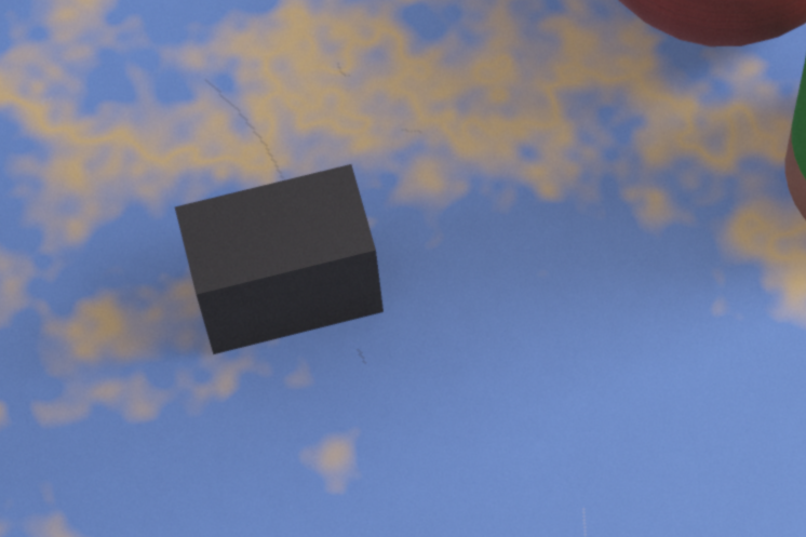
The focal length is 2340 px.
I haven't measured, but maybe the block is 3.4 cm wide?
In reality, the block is 3.9 cm wide.
